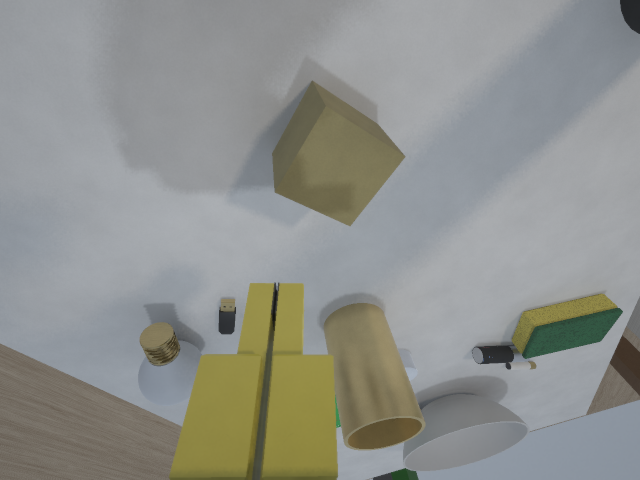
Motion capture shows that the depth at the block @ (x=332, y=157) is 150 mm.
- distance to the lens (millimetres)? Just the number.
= 150
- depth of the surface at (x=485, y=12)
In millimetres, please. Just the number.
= 163
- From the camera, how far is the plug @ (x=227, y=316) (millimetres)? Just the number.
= 275
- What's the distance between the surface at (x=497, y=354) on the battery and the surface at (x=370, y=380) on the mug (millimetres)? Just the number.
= 225
